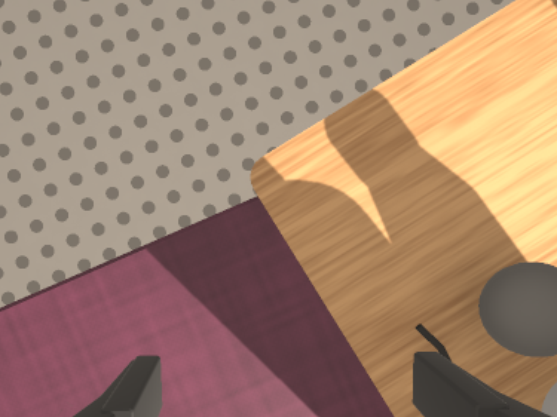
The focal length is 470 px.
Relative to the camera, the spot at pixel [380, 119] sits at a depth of 24.4 centimetres.
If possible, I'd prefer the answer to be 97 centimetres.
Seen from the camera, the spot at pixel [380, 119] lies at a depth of 24.4 centimetres.
